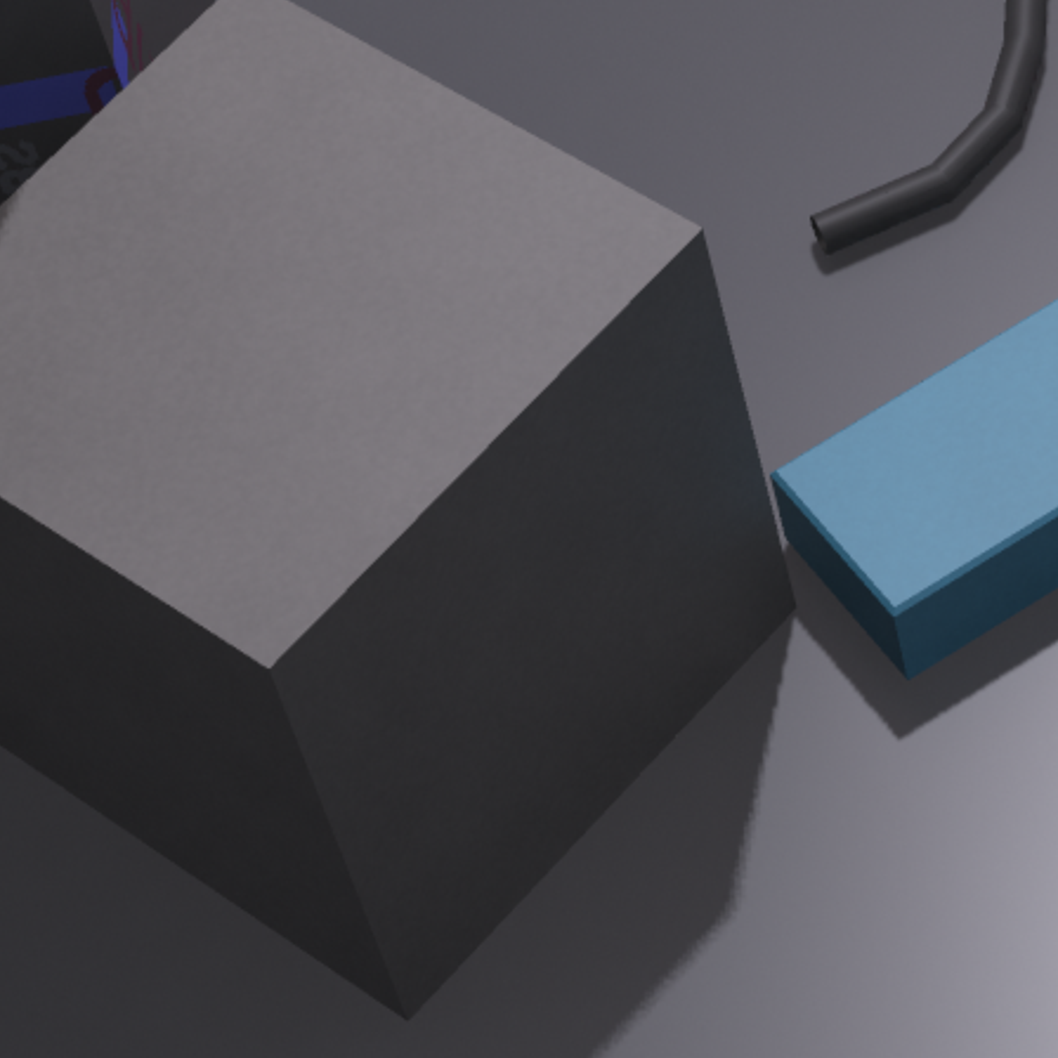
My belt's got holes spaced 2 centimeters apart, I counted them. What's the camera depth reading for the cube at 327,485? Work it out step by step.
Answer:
Physical size ≈ 7.0 cm
Edges: (25, 183), (645, 765)
Apparent size = √((645 − 25)² + (765 − 183)²) = 850 px
Focal length ≈ 5170 px
Distance from the camera = focal length × physical size / apparent size = 5170 × 7.0 / 850 = 42.6 cm
